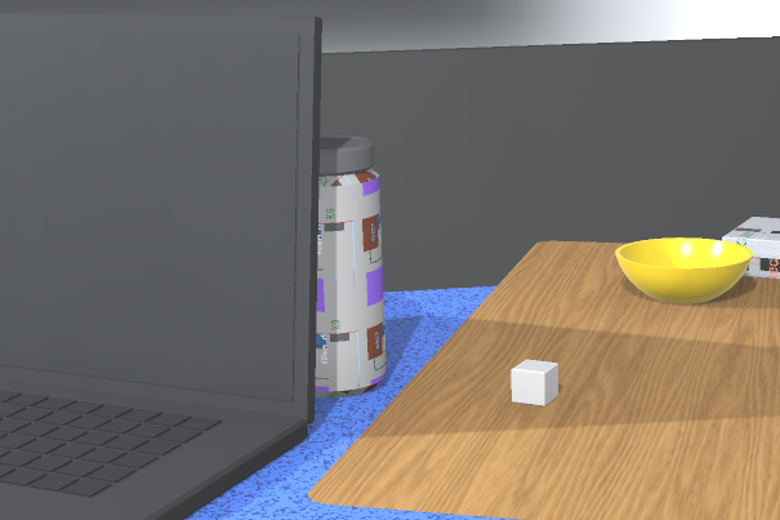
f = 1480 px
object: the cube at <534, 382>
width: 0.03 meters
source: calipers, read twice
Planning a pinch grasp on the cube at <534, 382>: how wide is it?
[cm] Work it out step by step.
Physical size = 3.0 cm (from the question)
So the width is 3.0 cm.
